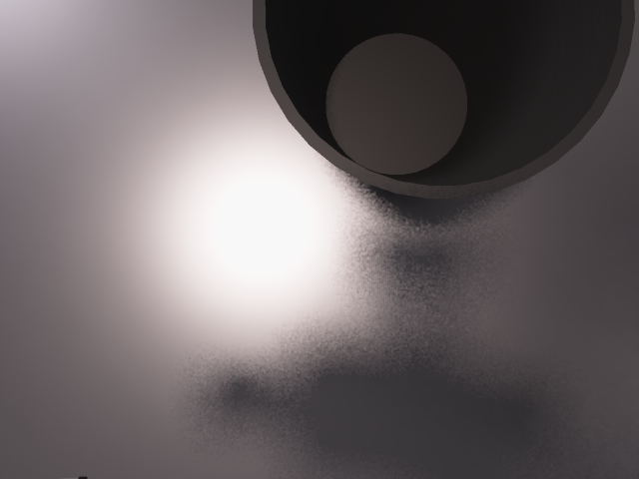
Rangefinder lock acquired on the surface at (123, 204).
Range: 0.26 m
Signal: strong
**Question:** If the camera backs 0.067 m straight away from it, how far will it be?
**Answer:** 0.327 m

